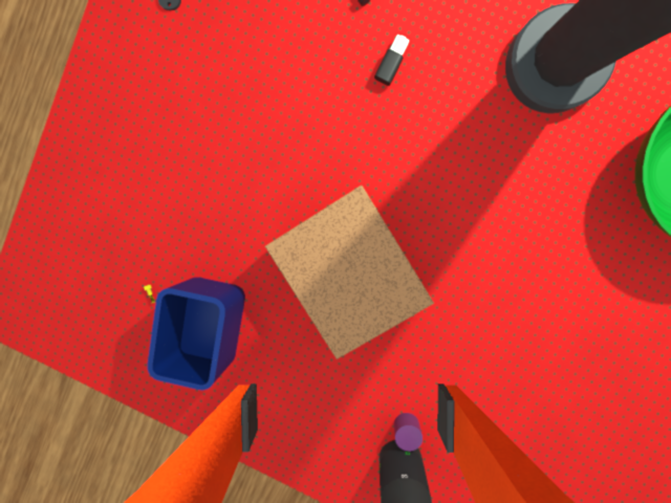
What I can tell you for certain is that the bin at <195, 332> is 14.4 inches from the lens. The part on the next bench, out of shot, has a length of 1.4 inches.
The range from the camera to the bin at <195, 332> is 14.4 inches.
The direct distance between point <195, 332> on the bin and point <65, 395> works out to 37.4 inches.
